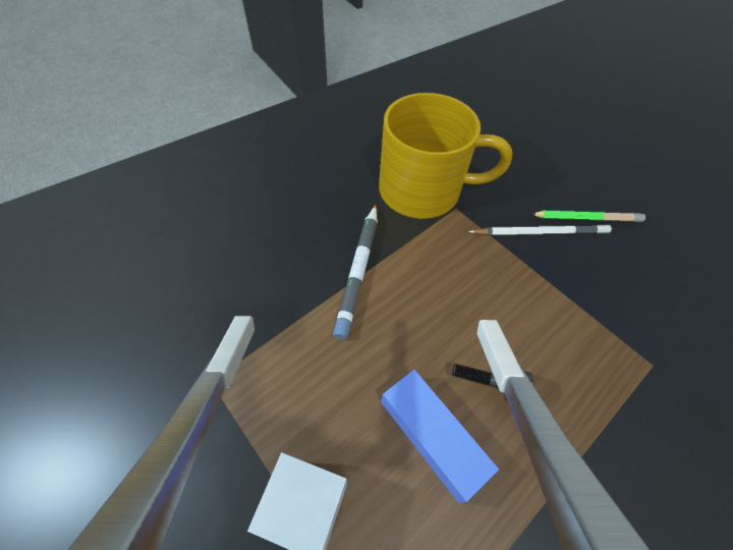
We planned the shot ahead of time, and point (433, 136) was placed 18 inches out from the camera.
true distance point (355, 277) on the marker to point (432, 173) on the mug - 5 inches
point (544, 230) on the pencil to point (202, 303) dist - 14.5 inches
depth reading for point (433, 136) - 18 inches
